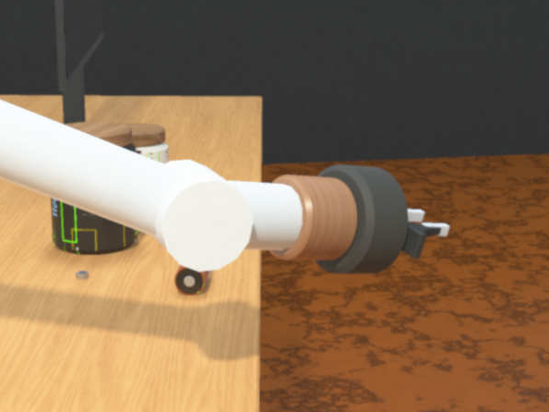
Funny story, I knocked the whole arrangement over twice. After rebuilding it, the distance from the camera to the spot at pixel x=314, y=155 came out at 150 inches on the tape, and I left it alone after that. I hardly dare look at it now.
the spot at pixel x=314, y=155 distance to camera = 150 inches.
